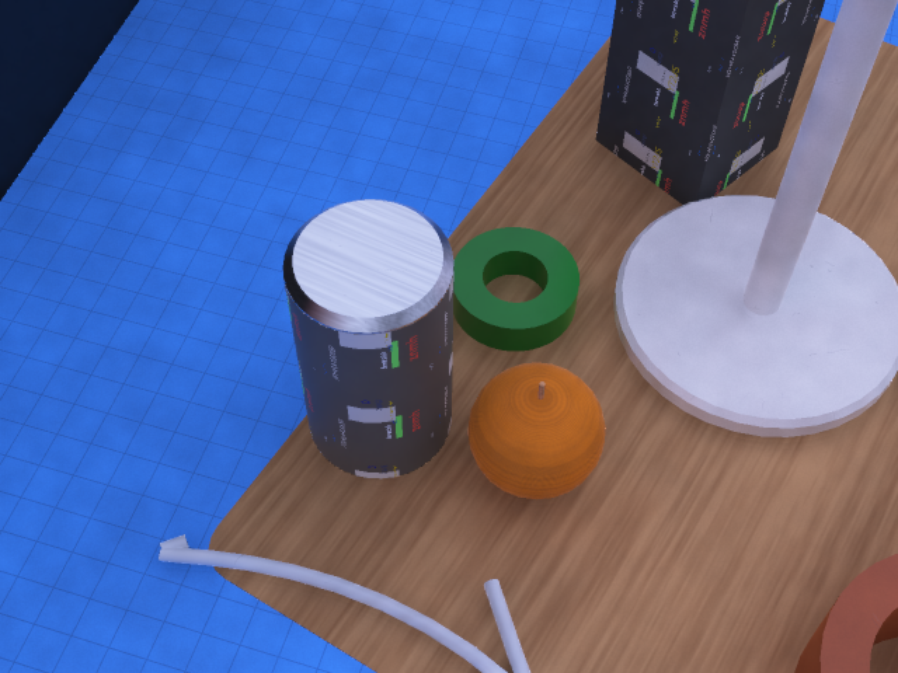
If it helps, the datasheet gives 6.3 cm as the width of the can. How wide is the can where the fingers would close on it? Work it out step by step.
Actual size = 6.3 cm (from the question)
Answer: 6.3 cm
